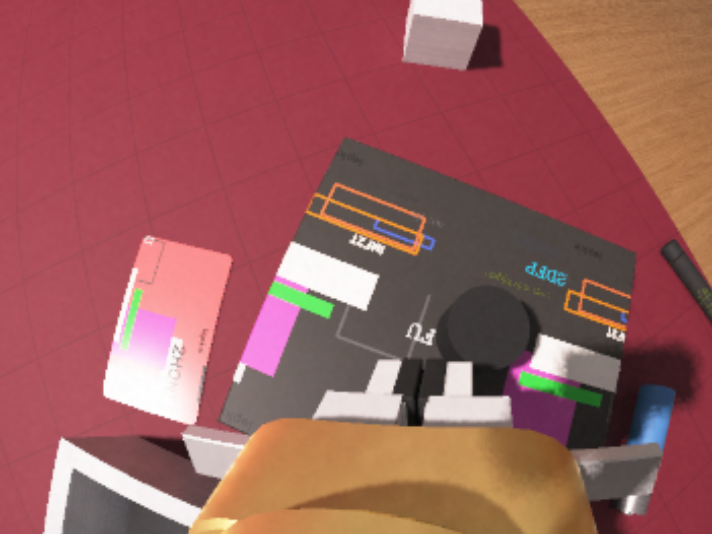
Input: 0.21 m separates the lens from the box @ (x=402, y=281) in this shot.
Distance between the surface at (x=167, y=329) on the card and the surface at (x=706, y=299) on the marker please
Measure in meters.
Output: 0.31
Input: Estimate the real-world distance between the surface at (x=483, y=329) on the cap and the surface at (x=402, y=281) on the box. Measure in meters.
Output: 0.05
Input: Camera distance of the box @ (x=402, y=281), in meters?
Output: 0.21
